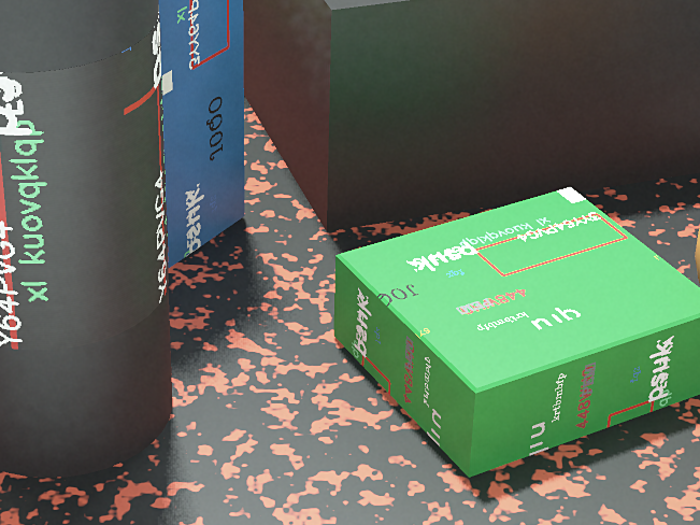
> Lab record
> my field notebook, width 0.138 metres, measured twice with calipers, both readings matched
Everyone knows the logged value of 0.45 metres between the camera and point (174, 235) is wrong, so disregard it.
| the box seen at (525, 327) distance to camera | 0.472 metres |
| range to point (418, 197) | 0.566 metres |
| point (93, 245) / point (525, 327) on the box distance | 0.117 metres |
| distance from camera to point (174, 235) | 0.537 metres |
